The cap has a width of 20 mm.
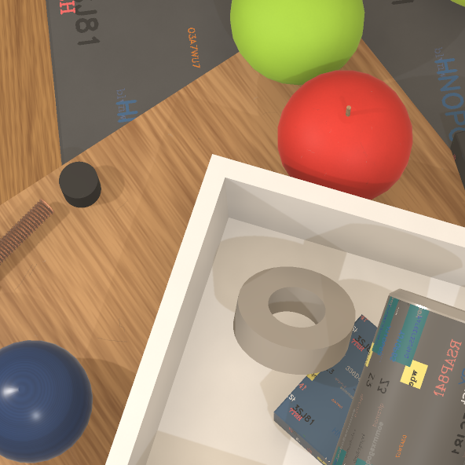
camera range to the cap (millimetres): 758
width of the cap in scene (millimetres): 20
